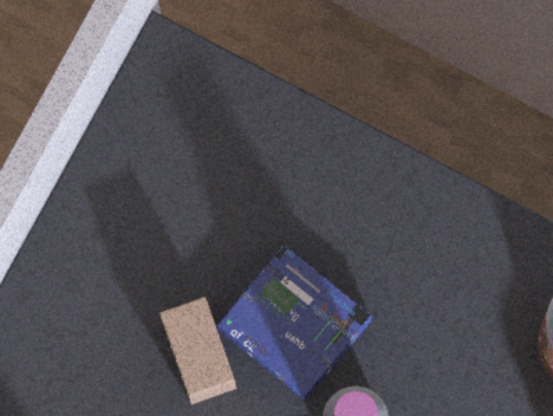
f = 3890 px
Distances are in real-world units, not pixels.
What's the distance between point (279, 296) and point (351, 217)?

It's about 0.09 m.

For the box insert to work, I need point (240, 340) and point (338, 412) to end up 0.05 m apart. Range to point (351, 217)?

2.83 m or so.

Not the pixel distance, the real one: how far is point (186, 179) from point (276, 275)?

Straight line: 0.1 m.

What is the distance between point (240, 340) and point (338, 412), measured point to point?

They're about 0.13 m apart.

